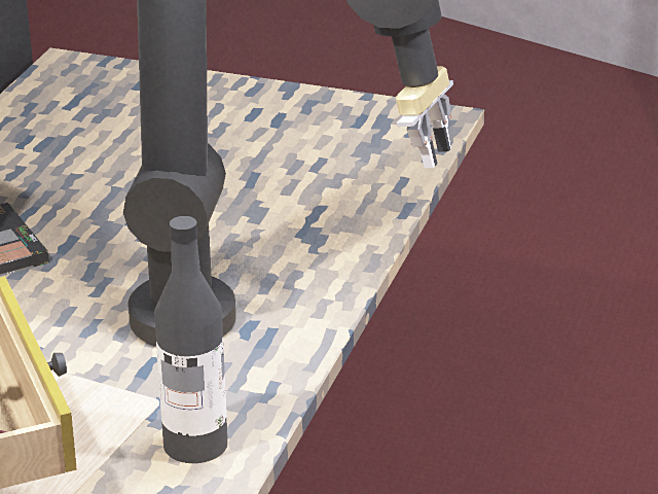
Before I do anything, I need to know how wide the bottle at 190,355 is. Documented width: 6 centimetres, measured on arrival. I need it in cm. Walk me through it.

Actual size = 6.0 cm, as given
So the width is 6.0 cm.
